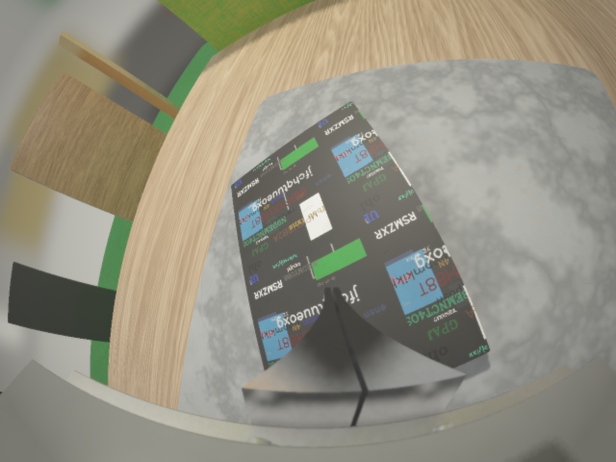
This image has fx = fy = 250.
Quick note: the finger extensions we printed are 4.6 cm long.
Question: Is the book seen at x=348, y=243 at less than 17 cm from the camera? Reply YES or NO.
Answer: YES

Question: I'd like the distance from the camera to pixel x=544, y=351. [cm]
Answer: 7.8 cm

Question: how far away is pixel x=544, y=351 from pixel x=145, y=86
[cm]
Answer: 188.9 cm

